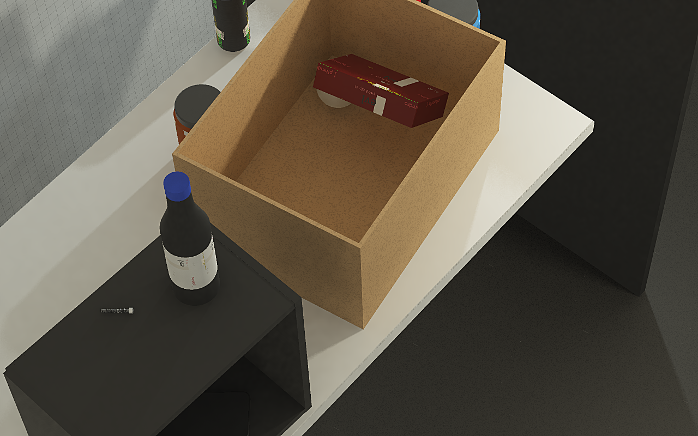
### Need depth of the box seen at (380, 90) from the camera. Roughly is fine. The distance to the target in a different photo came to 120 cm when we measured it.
255 cm

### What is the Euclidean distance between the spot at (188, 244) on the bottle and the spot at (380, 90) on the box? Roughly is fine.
56 cm

